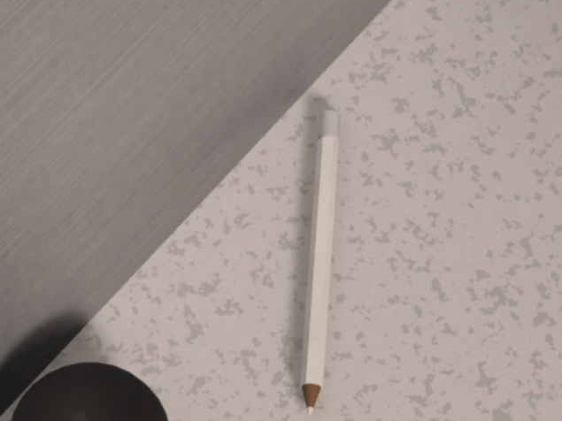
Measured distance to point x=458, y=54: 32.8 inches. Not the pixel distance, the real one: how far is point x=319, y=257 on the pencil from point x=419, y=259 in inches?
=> 1.7
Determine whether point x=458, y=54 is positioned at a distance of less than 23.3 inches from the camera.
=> no
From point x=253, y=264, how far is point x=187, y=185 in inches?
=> 1.8
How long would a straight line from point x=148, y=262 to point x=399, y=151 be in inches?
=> 4.7
